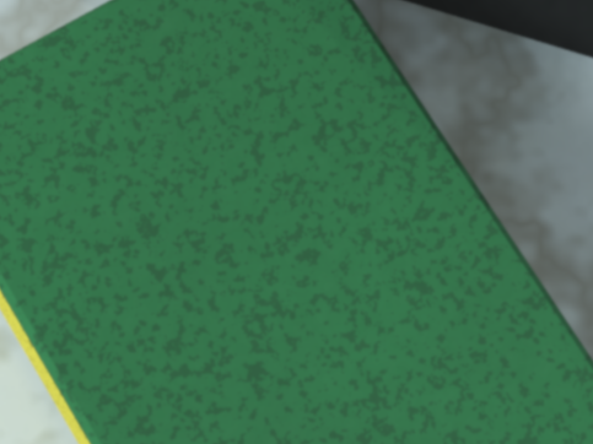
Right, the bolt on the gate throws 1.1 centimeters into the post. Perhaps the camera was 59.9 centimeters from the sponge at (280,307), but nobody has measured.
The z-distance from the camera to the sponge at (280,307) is 37.8 centimeters.
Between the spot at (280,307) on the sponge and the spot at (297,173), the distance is 2 centimeters.
